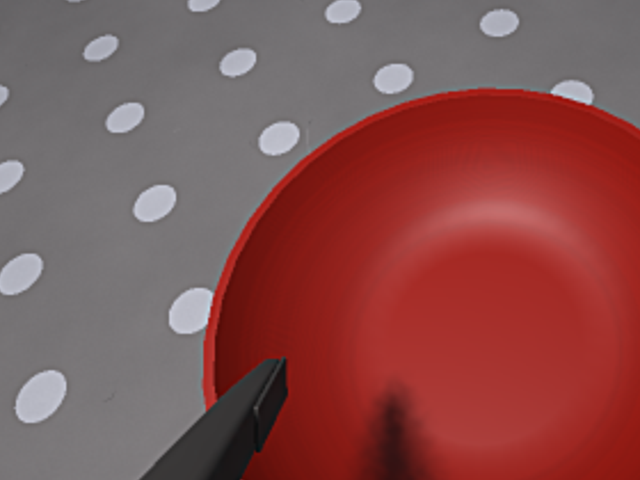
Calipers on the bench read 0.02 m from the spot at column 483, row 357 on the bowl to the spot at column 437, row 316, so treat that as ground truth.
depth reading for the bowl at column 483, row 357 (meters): 0.218
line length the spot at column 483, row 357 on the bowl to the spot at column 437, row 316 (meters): 0.02
